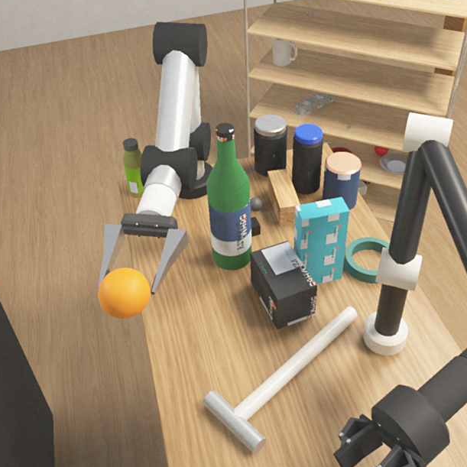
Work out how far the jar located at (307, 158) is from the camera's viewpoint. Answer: ~122.6 centimetres
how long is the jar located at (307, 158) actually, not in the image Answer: ~15.4 centimetres
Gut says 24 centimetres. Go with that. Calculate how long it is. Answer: ~15.4 centimetres
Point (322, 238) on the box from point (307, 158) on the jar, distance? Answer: ~25.2 centimetres
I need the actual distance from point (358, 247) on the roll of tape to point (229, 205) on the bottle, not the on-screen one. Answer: ~29.2 centimetres
